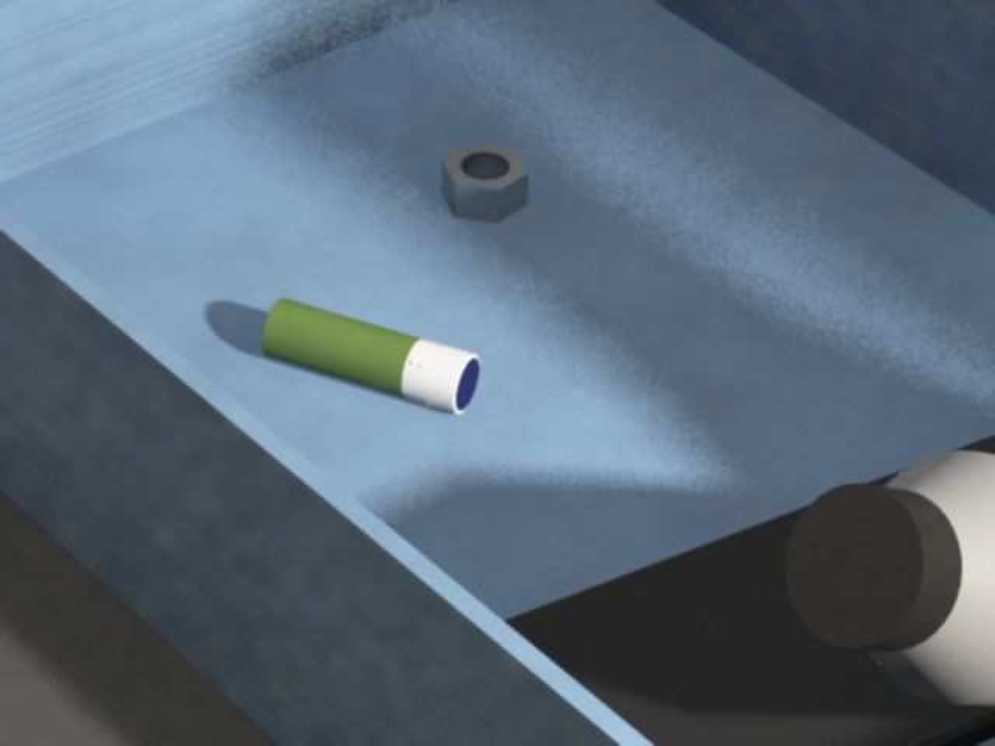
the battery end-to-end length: 0.052 m
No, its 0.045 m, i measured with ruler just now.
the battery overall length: 0.045 m
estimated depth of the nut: 0.75 m
